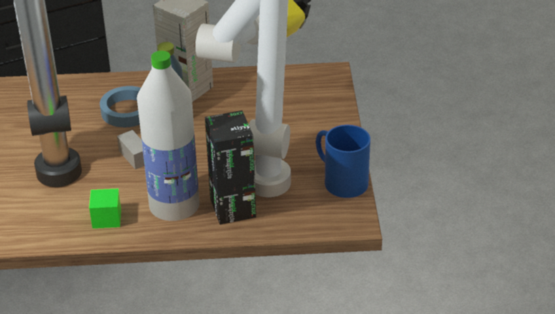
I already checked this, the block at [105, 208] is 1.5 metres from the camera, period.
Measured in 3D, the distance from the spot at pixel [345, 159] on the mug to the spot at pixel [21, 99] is 0.53 metres.
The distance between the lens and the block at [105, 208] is 1.5 metres.
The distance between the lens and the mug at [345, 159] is 1.52 metres.
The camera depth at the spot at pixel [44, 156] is 1.57 metres.
